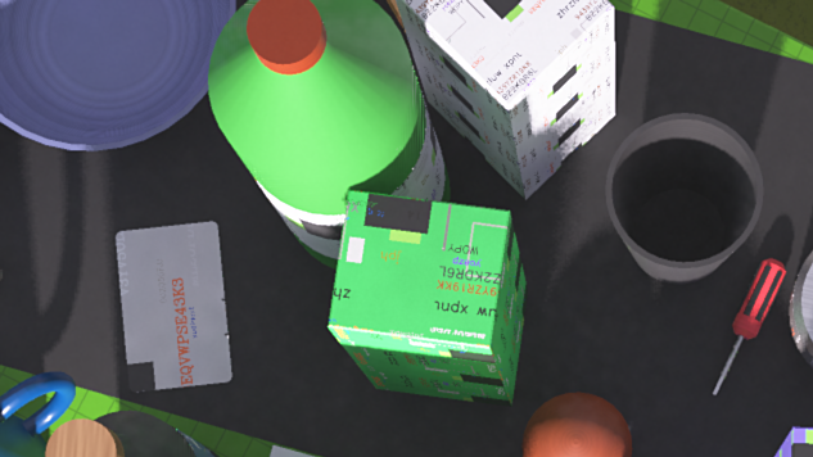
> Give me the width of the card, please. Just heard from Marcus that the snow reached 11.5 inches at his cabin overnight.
Approx. 2.1 inches.
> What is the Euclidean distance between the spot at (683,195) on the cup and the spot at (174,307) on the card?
Approx. 10.8 inches.
